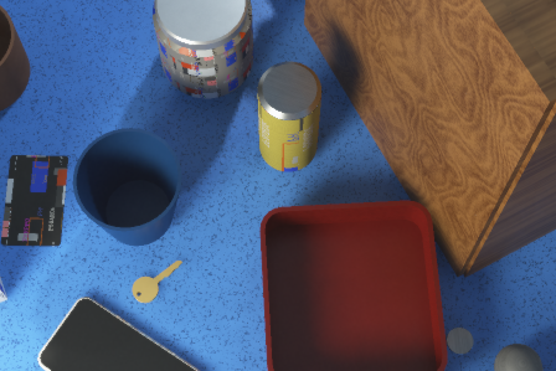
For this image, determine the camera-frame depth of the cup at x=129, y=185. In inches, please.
43.7 in

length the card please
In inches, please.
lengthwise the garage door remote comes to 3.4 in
3.3 in

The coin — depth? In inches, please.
41.2 in

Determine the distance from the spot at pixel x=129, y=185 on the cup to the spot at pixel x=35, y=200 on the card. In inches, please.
3.4 in

